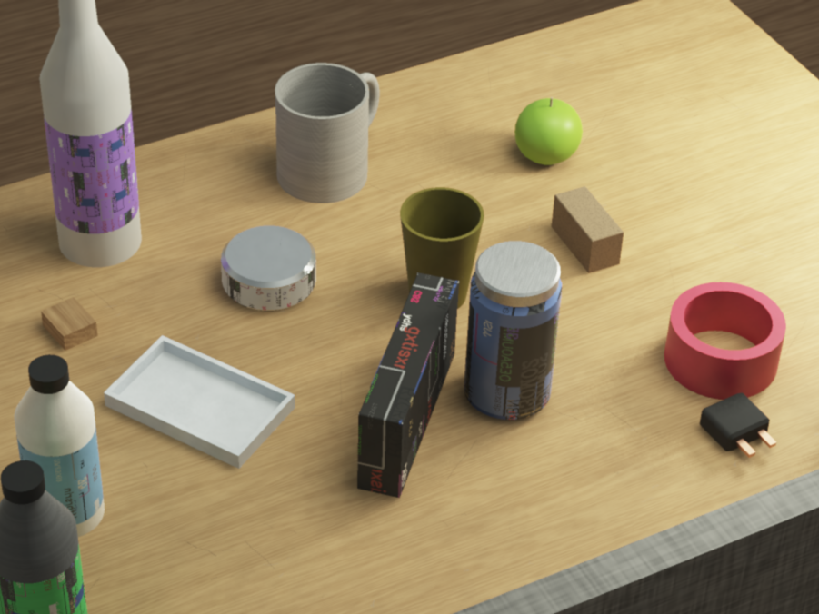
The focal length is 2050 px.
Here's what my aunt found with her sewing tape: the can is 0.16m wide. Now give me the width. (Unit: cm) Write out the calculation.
Physical span: about 16.0 cm (as stated)
There's nothing to calculate: the width is 16.0 cm.
